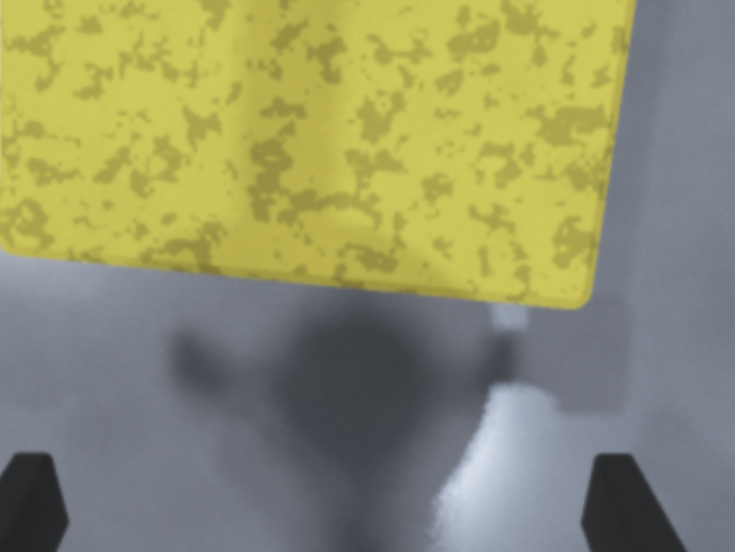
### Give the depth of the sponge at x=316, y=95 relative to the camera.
Roughly 0.124 m

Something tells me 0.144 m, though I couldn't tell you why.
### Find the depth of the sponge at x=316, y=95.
Roughly 0.124 m

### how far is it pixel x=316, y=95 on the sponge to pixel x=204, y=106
Roughly 0.018 m

